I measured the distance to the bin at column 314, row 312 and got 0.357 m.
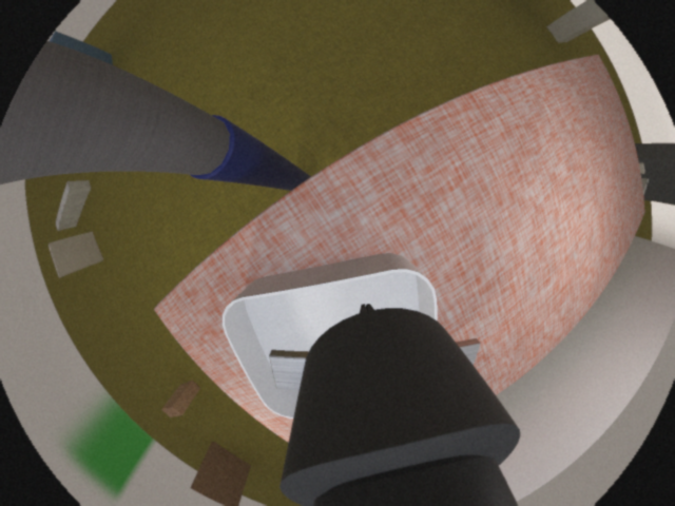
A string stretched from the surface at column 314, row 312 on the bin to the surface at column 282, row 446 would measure 2.591 m.
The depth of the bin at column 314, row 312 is 0.357 m.
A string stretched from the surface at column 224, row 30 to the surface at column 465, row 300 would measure 2.085 m.
